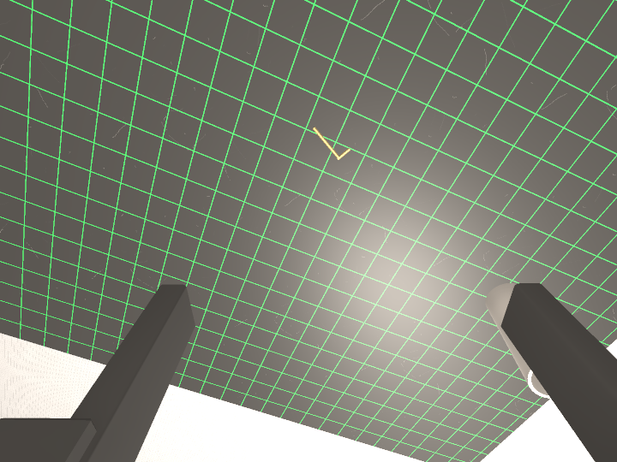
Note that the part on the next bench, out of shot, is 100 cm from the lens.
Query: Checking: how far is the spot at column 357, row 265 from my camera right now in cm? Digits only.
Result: 38.1
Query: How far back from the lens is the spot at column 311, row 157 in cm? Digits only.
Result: 32.9
